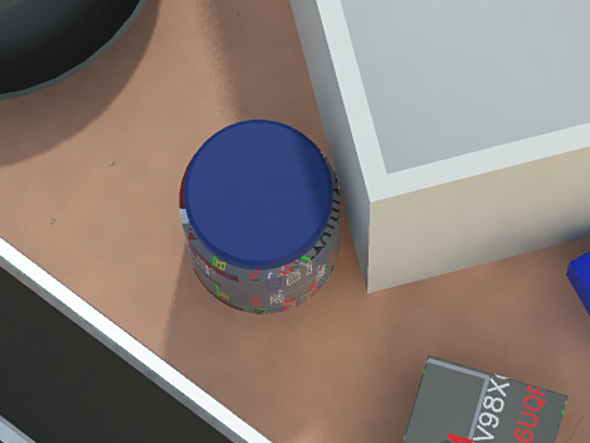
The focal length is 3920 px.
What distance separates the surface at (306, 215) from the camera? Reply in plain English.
Measured from the camera, the surface at (306, 215) is 1.76 m away.
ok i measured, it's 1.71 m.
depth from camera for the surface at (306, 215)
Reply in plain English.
The range from the camera to the surface at (306, 215) is 1.71 m.
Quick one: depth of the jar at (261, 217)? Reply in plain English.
The jar at (261, 217) is at a depth of 1.71 m.
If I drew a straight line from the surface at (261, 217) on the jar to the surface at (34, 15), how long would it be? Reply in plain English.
A string stretched from the surface at (261, 217) on the jar to the surface at (34, 15) would measure 0.19 m.
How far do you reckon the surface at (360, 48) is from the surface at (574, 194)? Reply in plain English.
Taking depth into account, the surface at (360, 48) and the surface at (574, 194) are 0.17 m apart.
